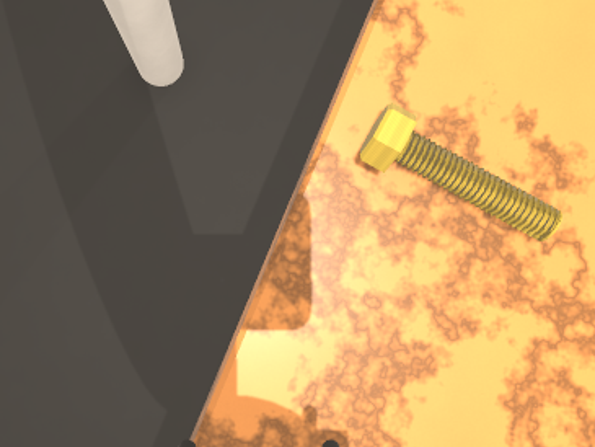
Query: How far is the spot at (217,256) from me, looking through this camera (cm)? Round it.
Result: 106 centimeters
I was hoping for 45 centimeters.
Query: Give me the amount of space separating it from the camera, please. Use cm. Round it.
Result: 106 centimeters
